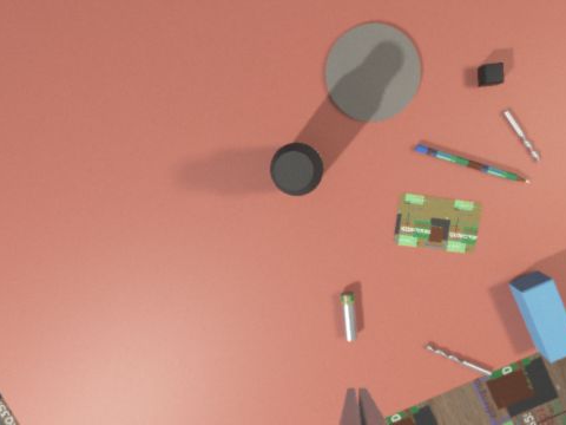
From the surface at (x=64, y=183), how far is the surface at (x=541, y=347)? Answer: 524 mm
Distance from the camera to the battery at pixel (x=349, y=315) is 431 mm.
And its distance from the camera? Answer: 431 mm
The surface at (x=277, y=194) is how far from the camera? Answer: 436 mm
